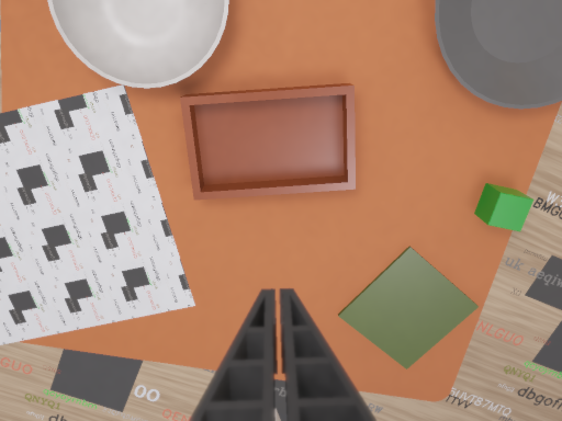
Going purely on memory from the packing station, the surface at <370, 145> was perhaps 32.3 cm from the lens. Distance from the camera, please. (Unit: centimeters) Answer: In camera coordinates, the surface at <370, 145> has a depth of 39.4 cm.
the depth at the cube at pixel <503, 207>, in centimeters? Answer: The depth of the cube at pixel <503, 207> is 38.4 cm.
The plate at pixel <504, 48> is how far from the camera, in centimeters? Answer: Seen from the camera, the plate at pixel <504, 48> lies at a depth of 36.6 cm.
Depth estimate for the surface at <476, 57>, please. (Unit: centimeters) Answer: Relative to the camera, the surface at <476, 57> sits at a depth of 36.3 cm.
